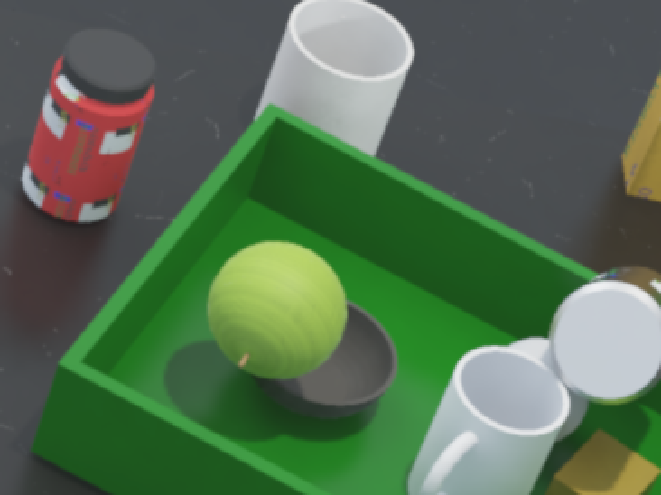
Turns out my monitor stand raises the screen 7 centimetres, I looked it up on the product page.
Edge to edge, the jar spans 6 centimetres.
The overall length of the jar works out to 12 centimetres.
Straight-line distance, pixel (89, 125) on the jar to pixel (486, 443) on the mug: 32 centimetres.
